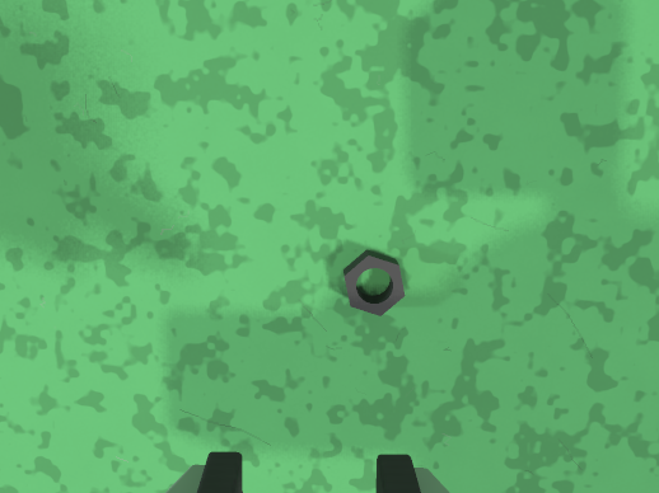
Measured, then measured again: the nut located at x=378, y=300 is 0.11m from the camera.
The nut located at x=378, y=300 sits 0.11m from the camera.
